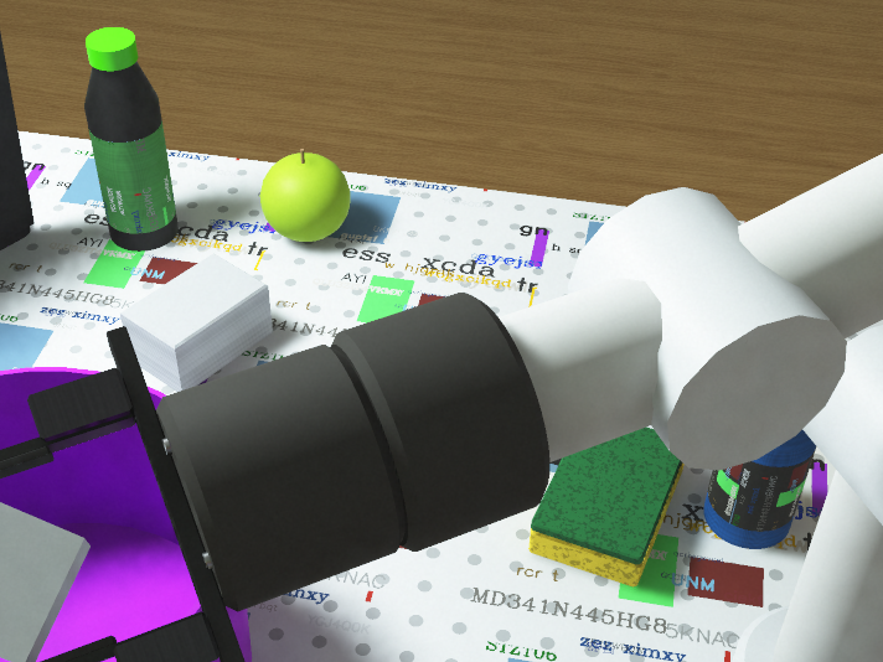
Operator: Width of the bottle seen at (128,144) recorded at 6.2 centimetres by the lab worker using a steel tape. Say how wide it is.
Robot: 6.2 centimetres
